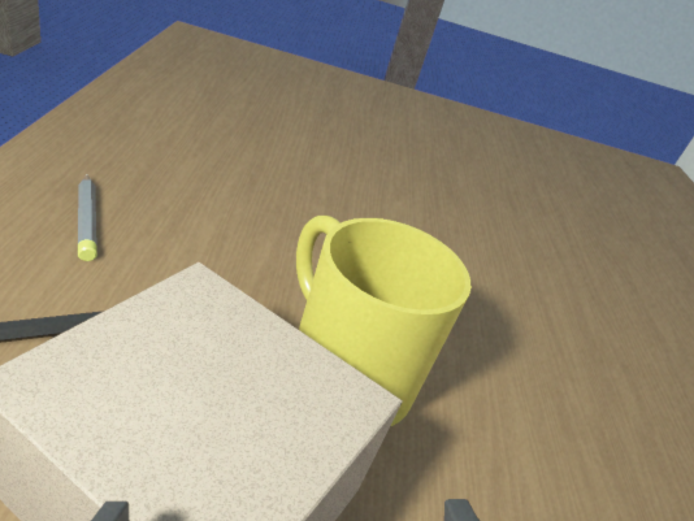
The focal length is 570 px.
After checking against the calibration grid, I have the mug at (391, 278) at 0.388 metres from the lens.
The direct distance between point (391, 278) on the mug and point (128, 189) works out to 0.262 metres.
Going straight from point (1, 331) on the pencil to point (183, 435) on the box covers 0.175 metres.
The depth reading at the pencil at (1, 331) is 0.33 metres.
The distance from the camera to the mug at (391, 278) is 0.388 metres.
